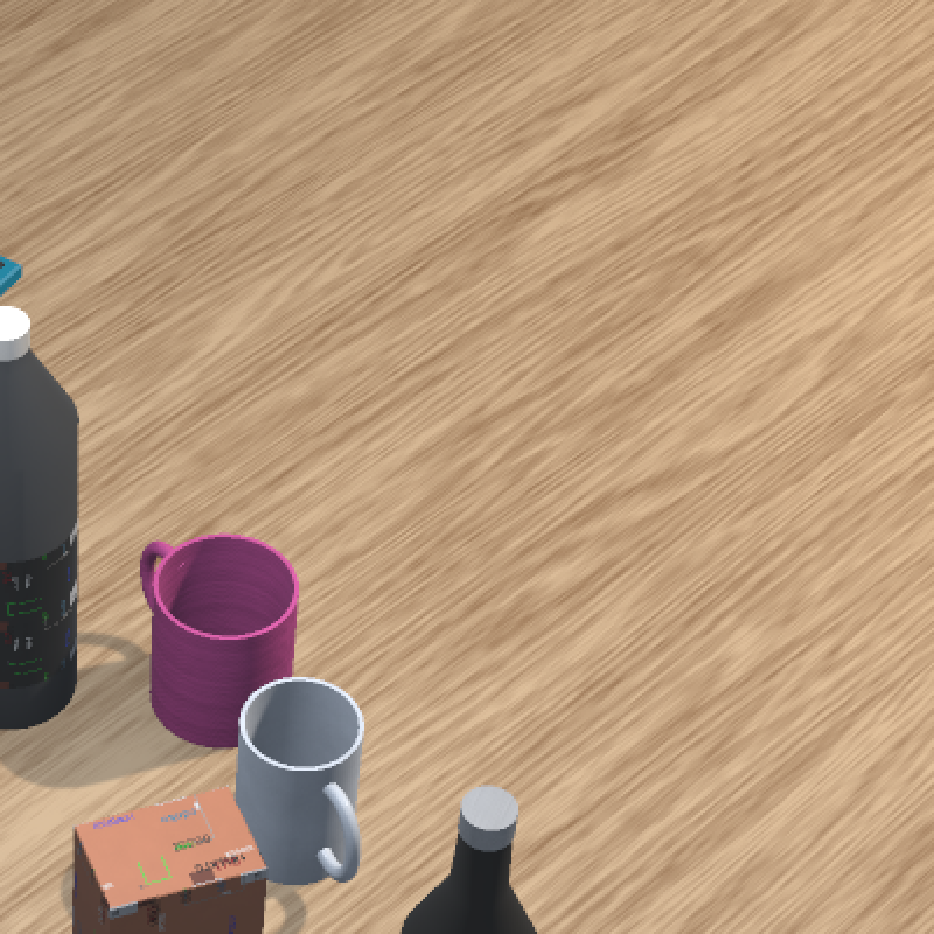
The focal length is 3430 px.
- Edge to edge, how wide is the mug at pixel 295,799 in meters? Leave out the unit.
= 0.07
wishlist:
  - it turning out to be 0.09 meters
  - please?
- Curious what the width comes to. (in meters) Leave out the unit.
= 0.07
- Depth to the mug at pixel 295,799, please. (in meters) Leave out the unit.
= 2.06
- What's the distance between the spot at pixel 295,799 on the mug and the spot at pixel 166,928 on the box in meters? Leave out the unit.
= 0.16
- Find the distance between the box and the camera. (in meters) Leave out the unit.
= 1.93
